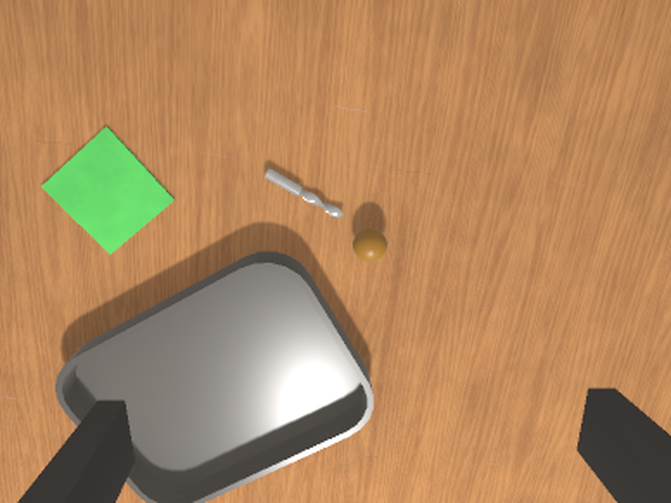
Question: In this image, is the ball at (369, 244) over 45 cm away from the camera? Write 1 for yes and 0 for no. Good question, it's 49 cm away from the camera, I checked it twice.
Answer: 1

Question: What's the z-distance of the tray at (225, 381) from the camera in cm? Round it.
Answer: 58 cm

